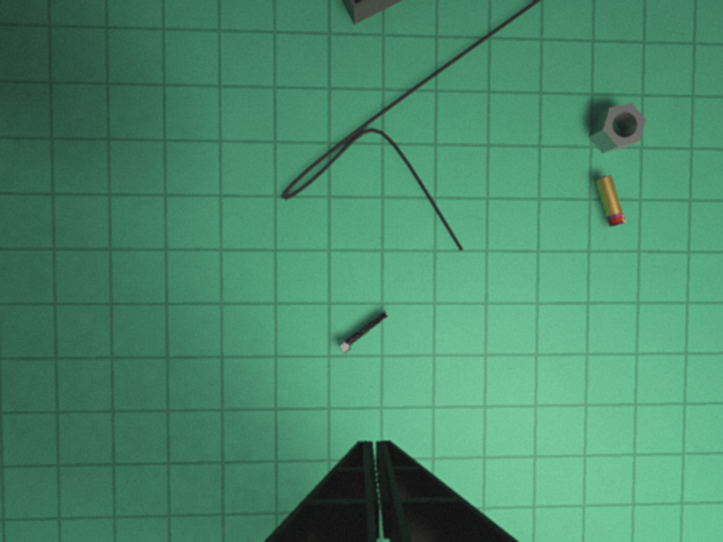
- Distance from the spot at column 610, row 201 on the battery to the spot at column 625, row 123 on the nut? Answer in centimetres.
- 8.1 cm
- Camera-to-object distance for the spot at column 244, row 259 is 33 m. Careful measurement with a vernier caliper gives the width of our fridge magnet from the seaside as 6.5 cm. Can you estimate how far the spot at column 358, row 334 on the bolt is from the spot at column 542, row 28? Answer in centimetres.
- 36.3 cm
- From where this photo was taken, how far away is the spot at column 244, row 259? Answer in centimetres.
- Roughly 33.3 cm. The 33 m figure must have the wrong number or unit.
